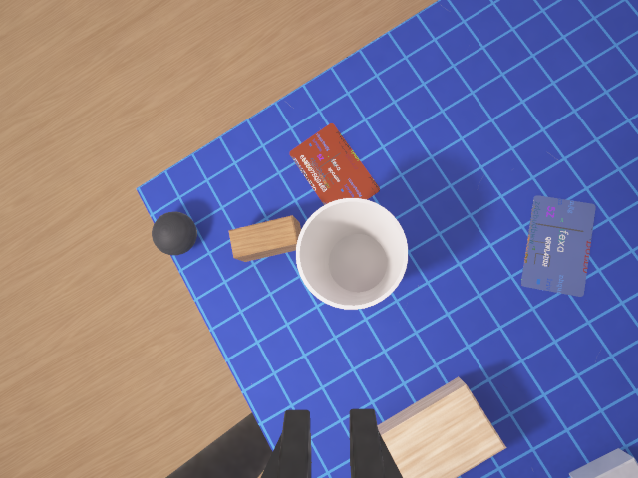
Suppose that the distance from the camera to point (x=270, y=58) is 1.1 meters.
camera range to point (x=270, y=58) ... 1.1 meters
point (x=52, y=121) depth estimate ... 1.15 meters
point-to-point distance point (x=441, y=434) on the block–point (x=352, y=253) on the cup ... 0.14 meters
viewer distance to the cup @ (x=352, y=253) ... 0.37 meters
